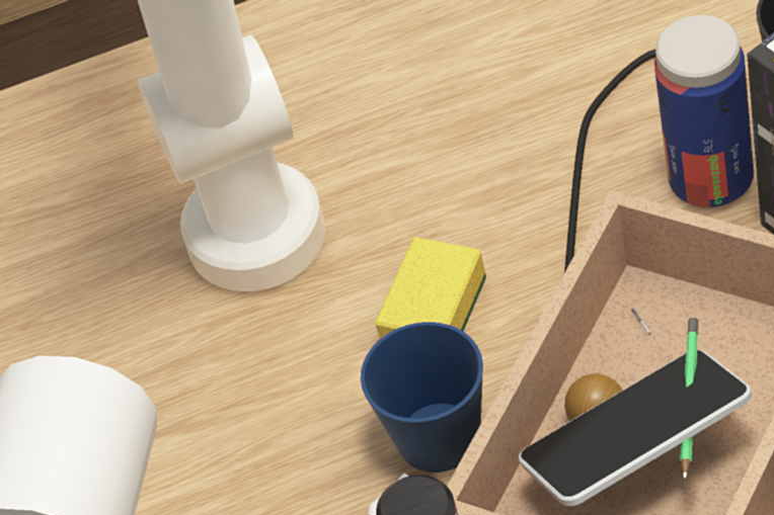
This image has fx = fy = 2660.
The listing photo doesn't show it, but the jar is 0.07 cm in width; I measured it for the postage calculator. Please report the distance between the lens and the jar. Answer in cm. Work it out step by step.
0.07 cm can't be right, so I'll go by the picture.
Actual span ~ 6.5 cm
Endpoints: (660, 114), (748, 107)
Span in pixels = sqrt((748 - 660)**2 + (114 - 107)**2) = 88 px
Depth = focal length * actual span / span in pixels = 2660 * 6.5 / 88 = 196.5 cm
